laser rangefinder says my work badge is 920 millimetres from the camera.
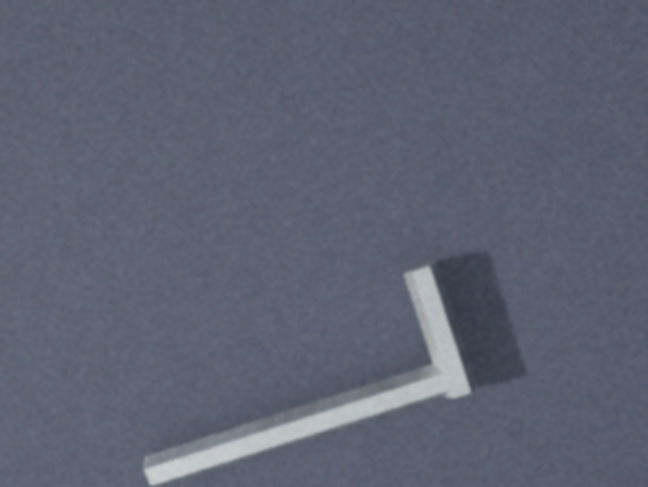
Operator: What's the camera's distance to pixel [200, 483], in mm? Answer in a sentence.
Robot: It's roughly 211 millimetres from the lens.
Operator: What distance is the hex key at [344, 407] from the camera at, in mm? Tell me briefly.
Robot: Around 200 millimetres.
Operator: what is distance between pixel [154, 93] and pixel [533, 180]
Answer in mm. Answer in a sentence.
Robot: I'd say 78 millimetres.
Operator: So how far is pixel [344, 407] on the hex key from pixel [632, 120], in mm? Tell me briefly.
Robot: Around 81 millimetres.
